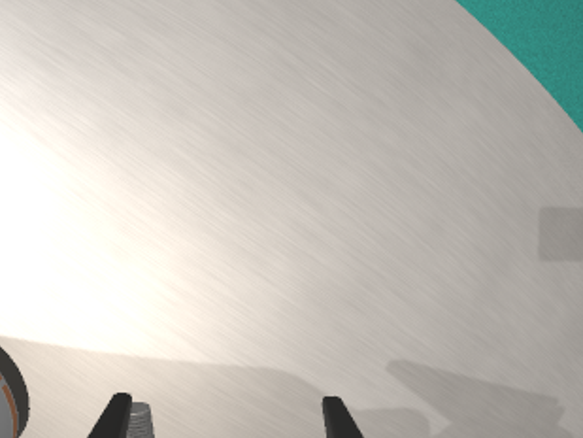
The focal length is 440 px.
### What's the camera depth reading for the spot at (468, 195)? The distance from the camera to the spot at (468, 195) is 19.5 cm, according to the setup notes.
19.5 cm.

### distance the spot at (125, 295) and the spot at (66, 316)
2.7 cm.

